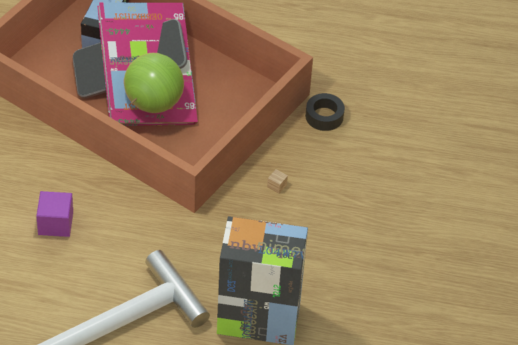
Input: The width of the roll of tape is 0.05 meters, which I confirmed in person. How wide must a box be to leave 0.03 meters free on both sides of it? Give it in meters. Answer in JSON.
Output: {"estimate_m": 0.11}
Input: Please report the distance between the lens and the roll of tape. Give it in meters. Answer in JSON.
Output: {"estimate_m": 2.28}
